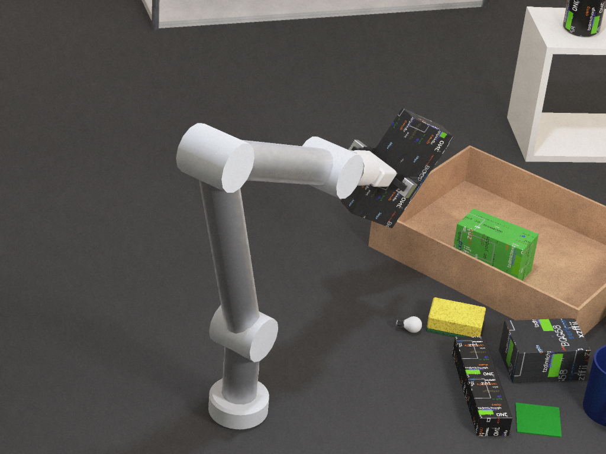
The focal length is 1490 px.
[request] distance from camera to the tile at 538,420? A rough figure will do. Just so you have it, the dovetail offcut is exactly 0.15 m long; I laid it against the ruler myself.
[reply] Approx. 2.2 m.
